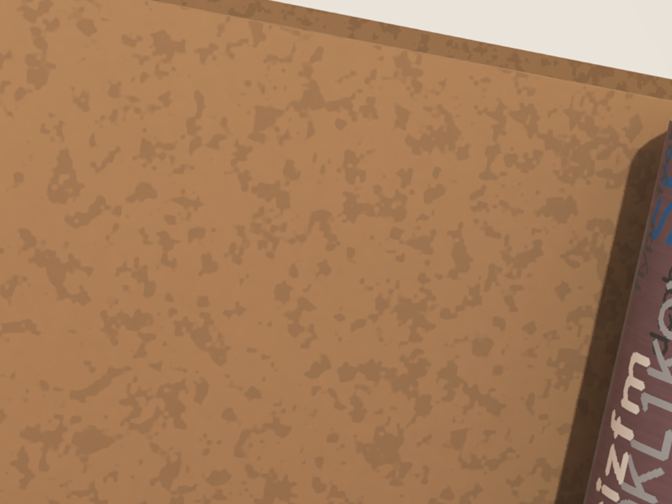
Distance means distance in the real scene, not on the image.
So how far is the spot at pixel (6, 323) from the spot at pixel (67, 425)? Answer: 0.9in
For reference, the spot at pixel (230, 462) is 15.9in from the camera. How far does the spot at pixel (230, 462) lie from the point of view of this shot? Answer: 15.9in
